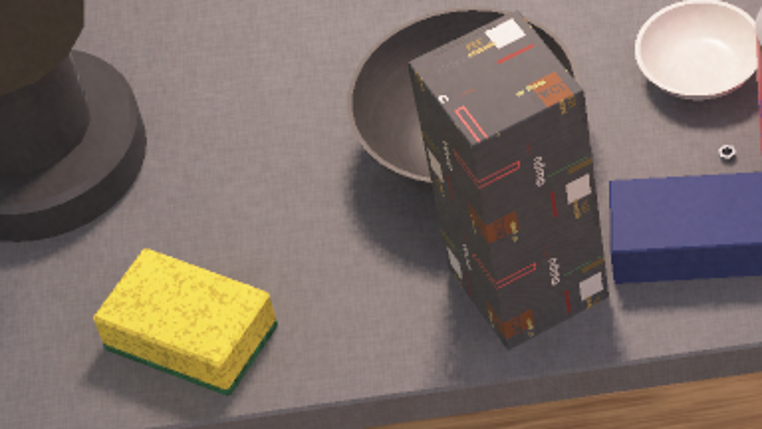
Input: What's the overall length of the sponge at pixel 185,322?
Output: My estimate is 0.3 feet.
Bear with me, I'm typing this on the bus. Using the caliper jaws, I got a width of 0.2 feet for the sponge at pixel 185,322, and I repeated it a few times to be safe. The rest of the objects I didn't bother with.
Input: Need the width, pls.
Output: 0.2 feet wide.
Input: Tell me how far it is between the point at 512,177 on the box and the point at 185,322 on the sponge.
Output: It comes to 0.7 feet.
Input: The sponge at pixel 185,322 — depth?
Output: 4.7 feet.
